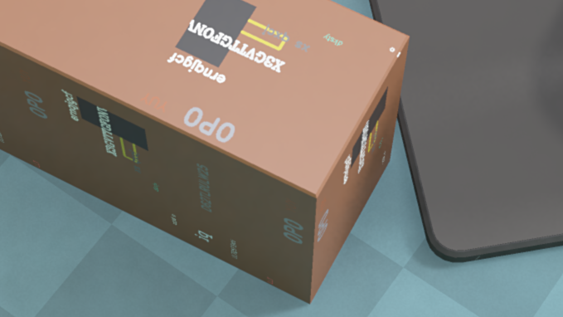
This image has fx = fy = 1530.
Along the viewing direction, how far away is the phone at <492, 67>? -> 57.1 cm
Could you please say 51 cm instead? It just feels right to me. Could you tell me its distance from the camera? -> 57.1 cm
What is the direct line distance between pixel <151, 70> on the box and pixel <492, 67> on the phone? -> 15.3 cm
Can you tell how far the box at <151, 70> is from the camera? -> 47.4 cm
